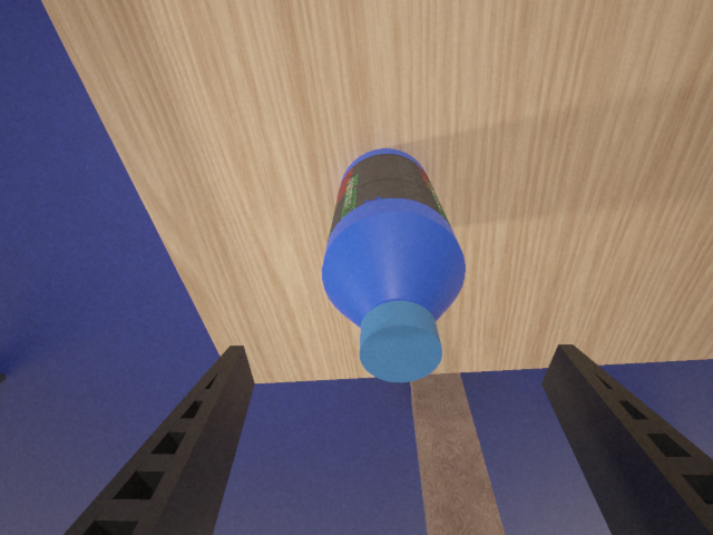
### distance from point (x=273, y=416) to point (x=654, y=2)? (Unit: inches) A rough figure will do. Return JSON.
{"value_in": 83}

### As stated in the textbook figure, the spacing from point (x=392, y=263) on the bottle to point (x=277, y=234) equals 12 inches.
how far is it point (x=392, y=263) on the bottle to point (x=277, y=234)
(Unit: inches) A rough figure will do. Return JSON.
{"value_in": 12}

